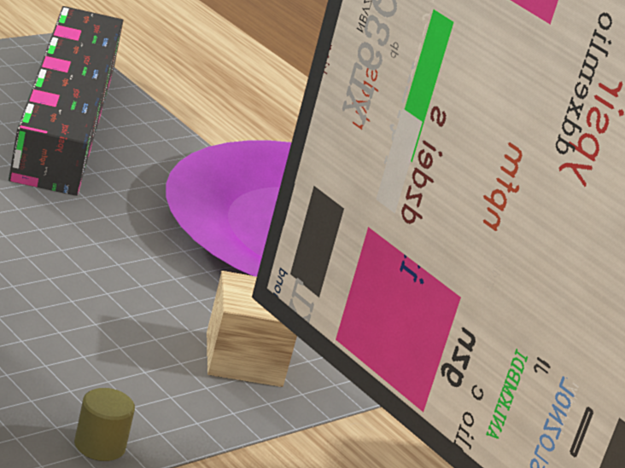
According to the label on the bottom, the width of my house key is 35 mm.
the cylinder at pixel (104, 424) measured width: 26 mm
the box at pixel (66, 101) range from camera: 1155 mm
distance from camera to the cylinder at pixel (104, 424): 906 mm
